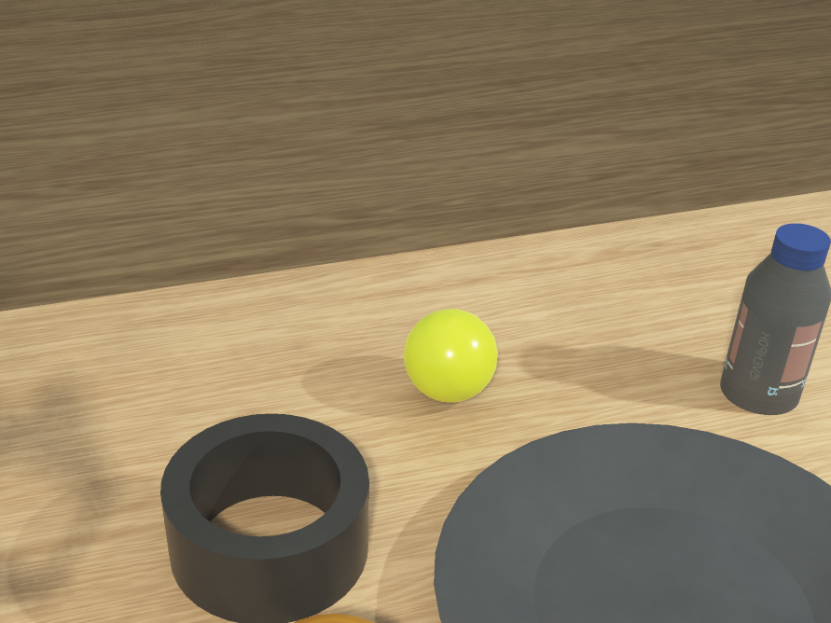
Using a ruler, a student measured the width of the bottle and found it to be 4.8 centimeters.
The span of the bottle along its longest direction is 11.9 centimeters.
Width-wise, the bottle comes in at 4.8 centimeters.
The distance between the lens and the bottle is 66 centimeters.
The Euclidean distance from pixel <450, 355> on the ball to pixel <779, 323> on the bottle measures 19 centimeters.
